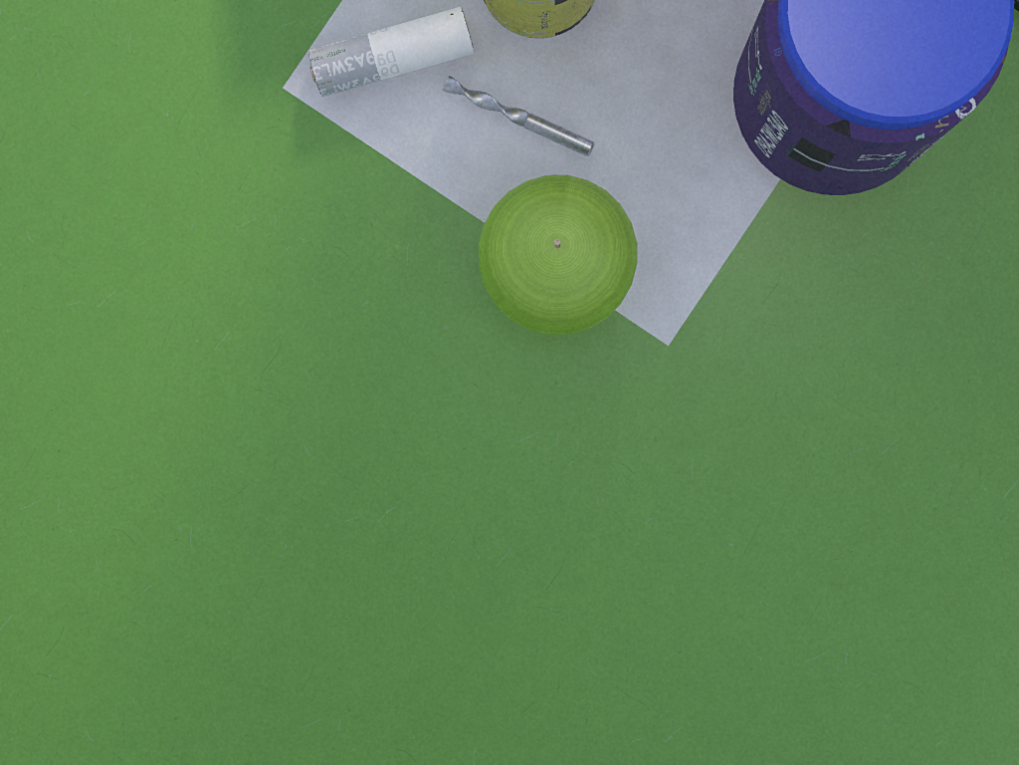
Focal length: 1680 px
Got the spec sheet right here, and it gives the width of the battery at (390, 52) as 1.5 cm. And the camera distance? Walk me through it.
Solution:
Real size = 1.5 cm (from the question)
Endpoints: (383, 29), (396, 75)
Apparent size = √((396 − 383)² + (75 − 29)²) = 48 px
Distance from the camera = focal length × real size / apparent size = 1680 × 1.5 / 48 = 52.5 cm
